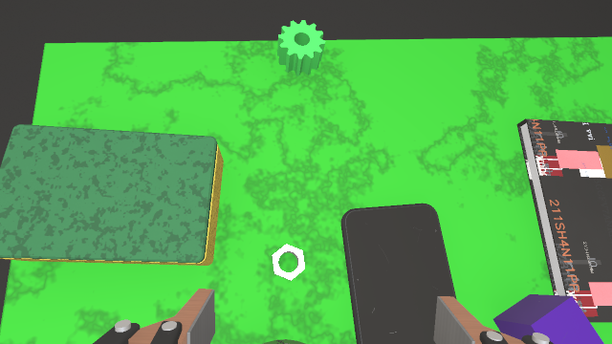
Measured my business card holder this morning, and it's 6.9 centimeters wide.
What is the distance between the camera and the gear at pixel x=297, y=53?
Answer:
24.3 centimeters.
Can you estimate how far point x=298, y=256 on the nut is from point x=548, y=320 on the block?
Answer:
14.8 centimeters.
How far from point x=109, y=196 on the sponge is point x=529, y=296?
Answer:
27.1 centimeters.
